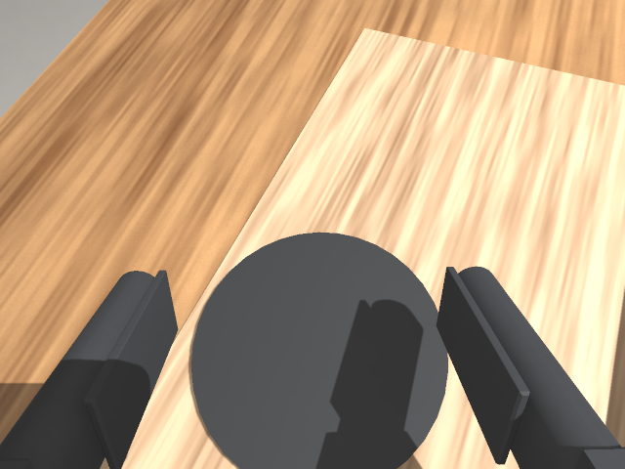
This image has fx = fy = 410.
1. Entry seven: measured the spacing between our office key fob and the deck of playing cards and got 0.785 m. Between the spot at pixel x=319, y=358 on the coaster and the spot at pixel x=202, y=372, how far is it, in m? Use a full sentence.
The Euclidean distance from the spot at pixel x=319, y=358 on the coaster to the spot at pixel x=202, y=372 measures 0.041 m.
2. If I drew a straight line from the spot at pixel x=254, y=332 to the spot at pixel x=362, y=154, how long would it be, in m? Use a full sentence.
The straight-line distance between the spot at pixel x=254, y=332 and the spot at pixel x=362, y=154 is 0.09 m.
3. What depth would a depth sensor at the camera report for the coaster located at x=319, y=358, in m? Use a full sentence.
The coaster located at x=319, y=358 is at a depth of 0.138 m.
